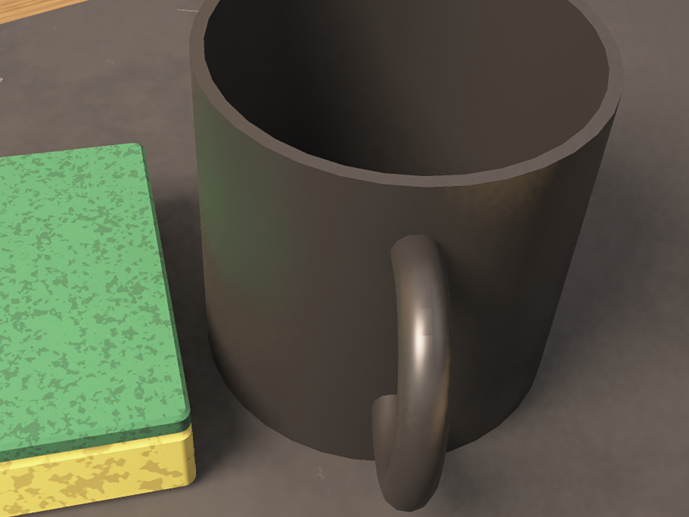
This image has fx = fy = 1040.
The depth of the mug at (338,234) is 19.8 cm.
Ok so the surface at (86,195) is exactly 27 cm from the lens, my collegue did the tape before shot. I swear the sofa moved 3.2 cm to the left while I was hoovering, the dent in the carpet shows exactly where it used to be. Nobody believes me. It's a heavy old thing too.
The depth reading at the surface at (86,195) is 27 cm.
